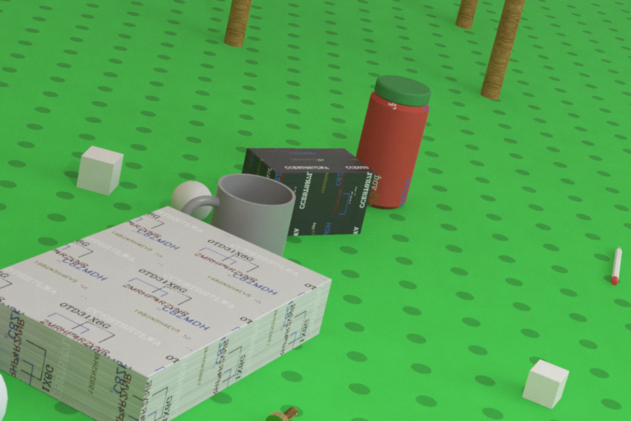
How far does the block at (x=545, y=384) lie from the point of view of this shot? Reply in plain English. Roughly 1.37 m.
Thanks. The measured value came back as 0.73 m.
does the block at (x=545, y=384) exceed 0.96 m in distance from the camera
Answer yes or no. no
